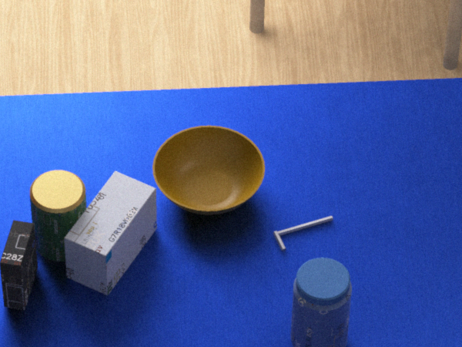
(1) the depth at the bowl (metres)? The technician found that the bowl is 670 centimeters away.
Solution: 6.7 m.
